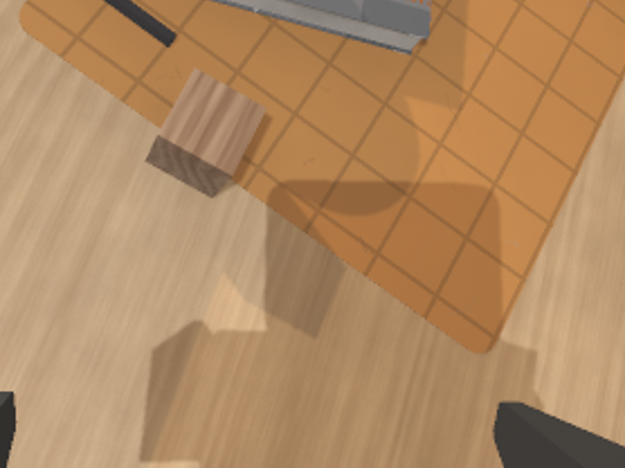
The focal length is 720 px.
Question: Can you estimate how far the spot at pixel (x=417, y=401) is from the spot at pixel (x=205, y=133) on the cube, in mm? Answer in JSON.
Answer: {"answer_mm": 159}

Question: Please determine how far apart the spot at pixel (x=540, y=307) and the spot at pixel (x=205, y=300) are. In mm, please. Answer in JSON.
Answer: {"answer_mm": 173}

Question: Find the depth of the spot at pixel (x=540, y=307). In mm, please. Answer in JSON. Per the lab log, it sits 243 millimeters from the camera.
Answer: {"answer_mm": 243}

